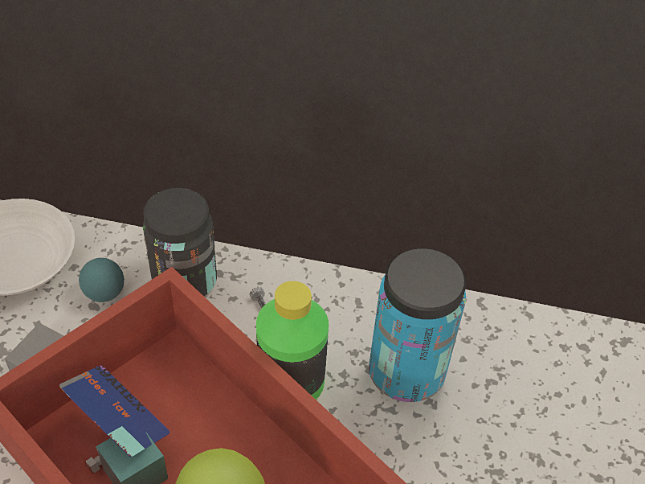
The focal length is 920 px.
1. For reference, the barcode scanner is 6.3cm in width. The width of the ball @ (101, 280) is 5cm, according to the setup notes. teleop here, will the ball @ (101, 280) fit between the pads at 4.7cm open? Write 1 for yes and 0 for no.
0
